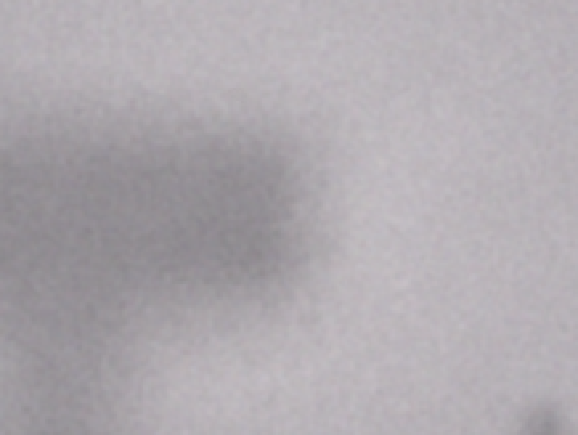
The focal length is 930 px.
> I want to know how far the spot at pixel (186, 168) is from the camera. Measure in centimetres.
14.5
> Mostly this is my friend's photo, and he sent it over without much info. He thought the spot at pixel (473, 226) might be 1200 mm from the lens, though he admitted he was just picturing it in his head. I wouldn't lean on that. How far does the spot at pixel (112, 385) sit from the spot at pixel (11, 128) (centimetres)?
4.1
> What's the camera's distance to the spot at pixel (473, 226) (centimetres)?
14.9
